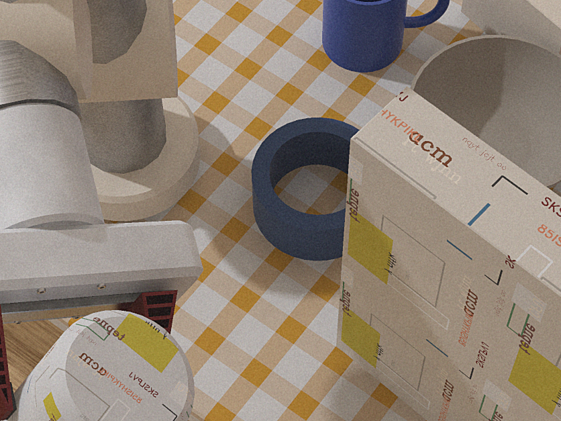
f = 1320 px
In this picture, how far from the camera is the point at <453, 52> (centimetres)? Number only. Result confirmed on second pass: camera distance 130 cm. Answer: 130
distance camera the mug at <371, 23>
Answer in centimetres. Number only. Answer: 129.2
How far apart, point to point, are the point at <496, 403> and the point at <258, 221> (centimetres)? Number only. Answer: 32.9
